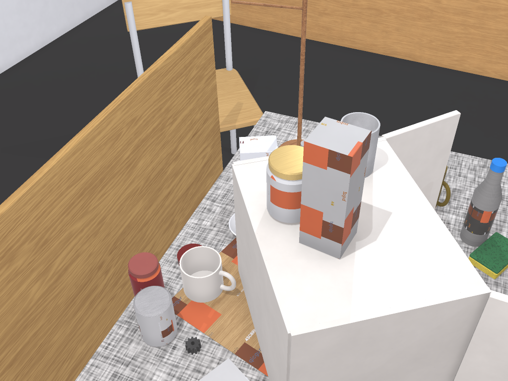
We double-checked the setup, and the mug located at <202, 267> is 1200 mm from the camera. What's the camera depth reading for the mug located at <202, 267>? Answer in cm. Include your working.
Depth = 120.0 cm (from the question)
So the depth is 120.0 cm.
